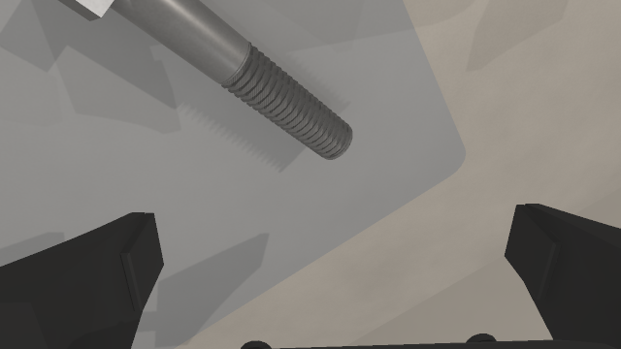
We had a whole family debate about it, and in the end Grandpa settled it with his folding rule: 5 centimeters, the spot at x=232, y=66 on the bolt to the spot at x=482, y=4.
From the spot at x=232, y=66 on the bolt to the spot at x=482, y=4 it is 5 centimeters.
